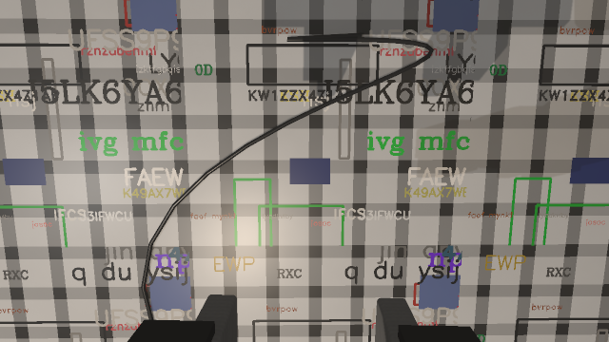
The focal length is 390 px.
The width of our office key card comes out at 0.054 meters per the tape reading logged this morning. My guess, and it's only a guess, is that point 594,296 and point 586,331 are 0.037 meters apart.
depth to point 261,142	0.281 meters
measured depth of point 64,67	0.271 meters
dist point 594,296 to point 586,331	0.029 meters
